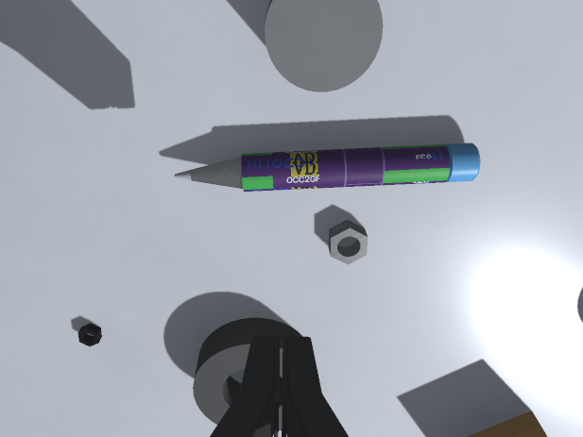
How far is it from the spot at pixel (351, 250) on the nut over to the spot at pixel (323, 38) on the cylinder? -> 96 millimetres
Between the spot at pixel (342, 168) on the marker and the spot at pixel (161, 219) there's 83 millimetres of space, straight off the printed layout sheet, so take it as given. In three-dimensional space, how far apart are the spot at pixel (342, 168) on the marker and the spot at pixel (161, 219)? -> 83 millimetres
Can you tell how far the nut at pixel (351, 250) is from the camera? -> 218 millimetres
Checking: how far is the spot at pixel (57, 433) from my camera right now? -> 269 millimetres
